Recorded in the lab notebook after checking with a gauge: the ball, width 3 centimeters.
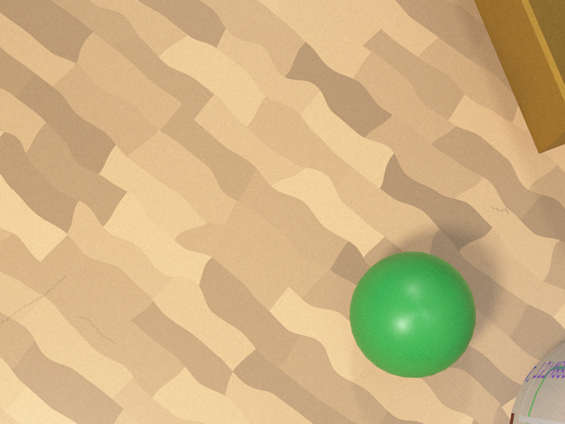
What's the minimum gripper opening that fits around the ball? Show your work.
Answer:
Physical span ≈ 3.0 cm (given)
Answer: 3.0 cm
